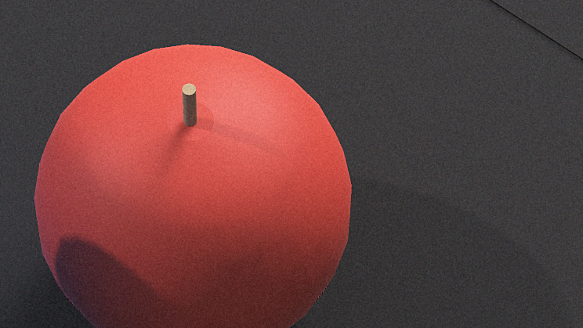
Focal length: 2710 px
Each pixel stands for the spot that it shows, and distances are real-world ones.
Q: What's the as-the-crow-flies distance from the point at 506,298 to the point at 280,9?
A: Roughly 8.4 centimetres.
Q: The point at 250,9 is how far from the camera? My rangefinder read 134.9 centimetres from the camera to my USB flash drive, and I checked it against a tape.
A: Around 57.6 centimetres.
